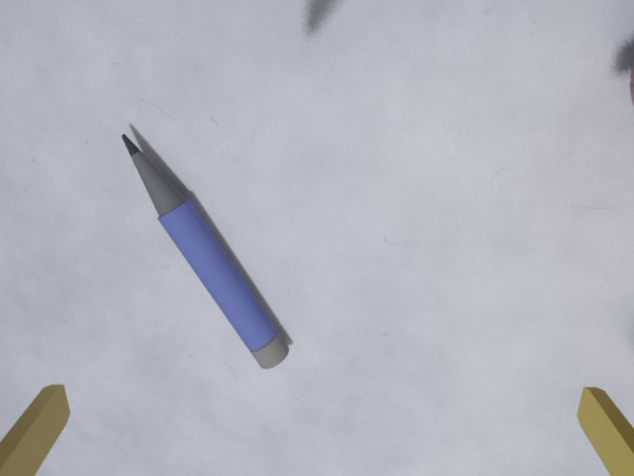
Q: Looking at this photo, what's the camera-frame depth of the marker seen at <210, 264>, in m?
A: 0.246
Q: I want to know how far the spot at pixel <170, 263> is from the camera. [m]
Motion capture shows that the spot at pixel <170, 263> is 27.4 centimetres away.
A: 0.274
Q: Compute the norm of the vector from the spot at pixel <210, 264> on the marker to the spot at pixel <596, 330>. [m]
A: 0.172
